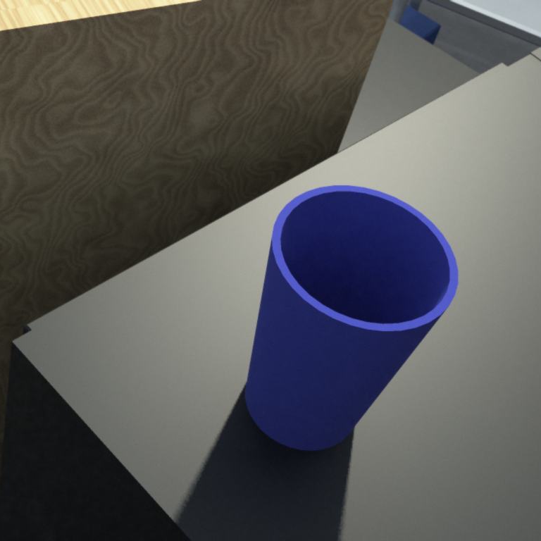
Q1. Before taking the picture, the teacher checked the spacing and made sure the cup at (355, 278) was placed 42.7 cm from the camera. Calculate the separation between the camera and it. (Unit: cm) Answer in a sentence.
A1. It's 42.7 cm, as stated.

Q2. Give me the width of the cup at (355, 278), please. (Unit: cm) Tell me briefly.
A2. 6.1 cm wide.

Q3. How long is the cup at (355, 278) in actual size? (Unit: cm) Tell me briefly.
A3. 10.2 cm.

